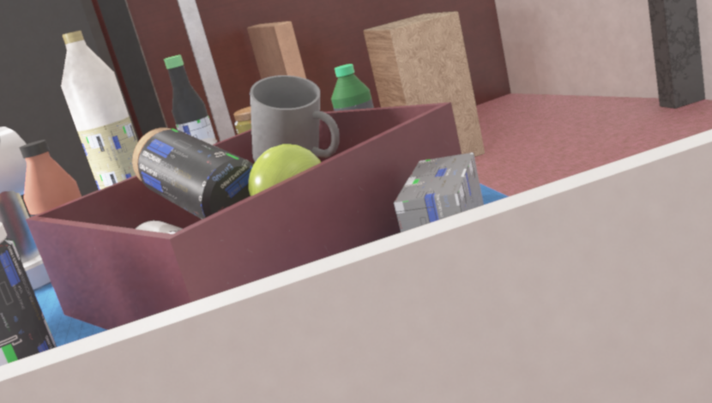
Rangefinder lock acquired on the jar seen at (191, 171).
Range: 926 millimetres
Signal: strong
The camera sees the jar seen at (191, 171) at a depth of 926 millimetres.
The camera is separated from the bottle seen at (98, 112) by 1479 millimetres.
